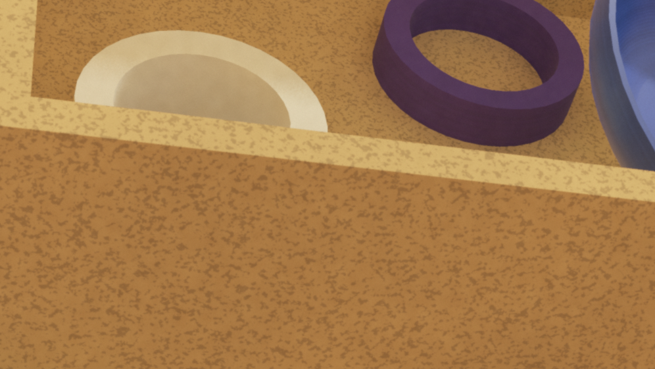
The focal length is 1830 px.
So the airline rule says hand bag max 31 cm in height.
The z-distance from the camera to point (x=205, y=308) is 54.1 cm.
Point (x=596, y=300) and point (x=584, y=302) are 0.3 cm apart.
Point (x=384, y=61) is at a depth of 88.5 cm.
